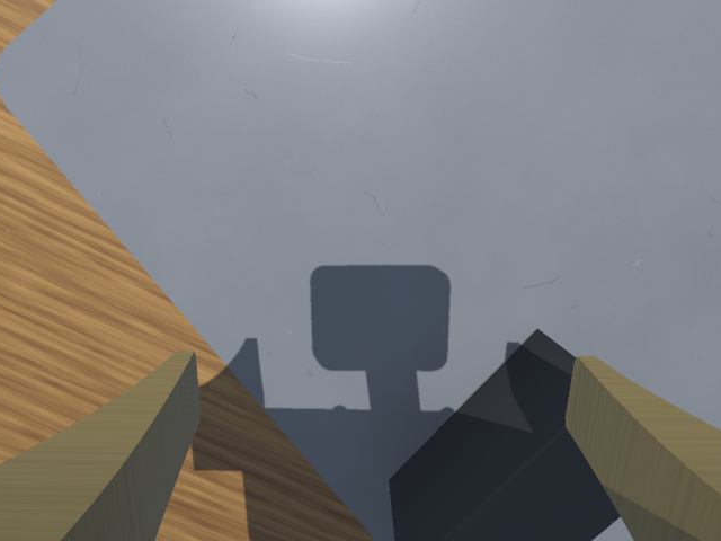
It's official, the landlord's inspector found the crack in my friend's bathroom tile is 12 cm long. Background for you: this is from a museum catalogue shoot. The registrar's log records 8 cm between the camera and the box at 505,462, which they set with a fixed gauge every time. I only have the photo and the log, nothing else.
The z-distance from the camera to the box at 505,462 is 8 cm.
